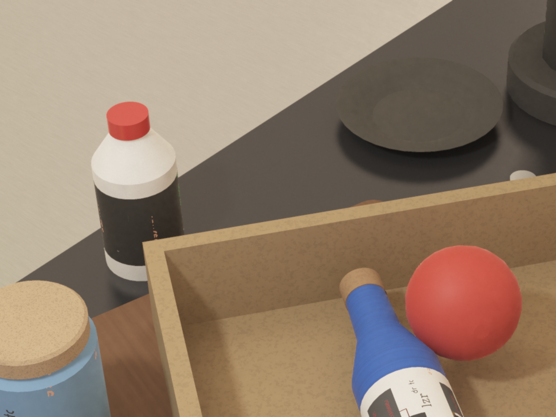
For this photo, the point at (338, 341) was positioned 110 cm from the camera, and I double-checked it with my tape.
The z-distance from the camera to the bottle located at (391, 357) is 99 cm.
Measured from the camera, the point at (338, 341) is 110 cm away.
